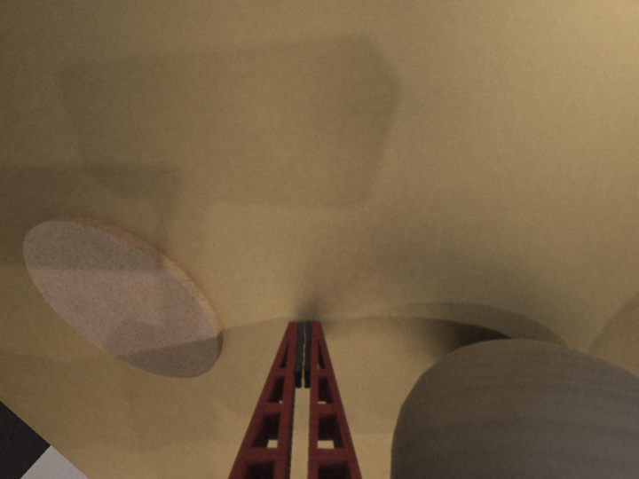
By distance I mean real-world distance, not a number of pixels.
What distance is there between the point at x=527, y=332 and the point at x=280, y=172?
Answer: 83 mm.
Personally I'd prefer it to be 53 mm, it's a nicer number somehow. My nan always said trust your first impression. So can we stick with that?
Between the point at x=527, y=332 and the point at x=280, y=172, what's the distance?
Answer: 83 mm.
